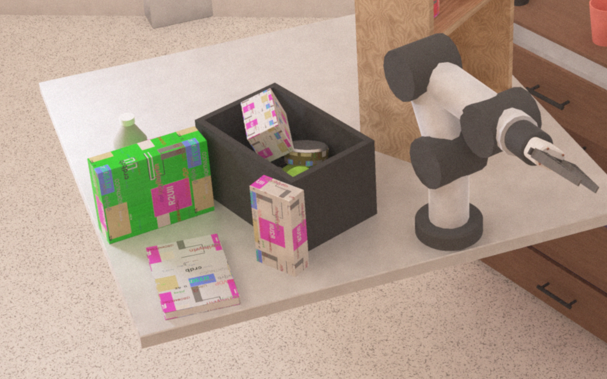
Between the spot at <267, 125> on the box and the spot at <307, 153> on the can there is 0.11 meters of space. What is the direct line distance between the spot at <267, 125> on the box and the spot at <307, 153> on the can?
0.11 meters

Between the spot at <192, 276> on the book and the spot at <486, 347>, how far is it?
1.49 meters

